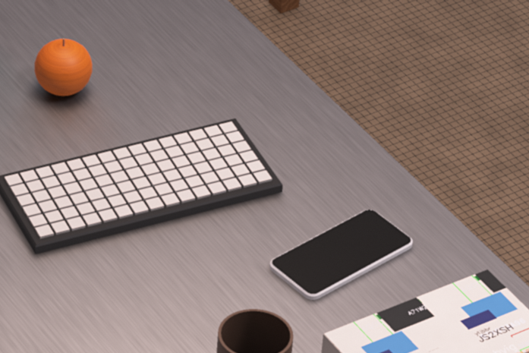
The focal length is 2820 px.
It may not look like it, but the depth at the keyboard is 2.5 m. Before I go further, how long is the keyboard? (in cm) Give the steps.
Depth = 250.0 cm (as stated)
Edges: (13, 215), (259, 154)
Apparent span = √((259 − 13)² + (215 − 154)²) = 253 px
Real span = depth × apparent span / focal length = 250.0 × 253 / 2820 = 22.4 cm
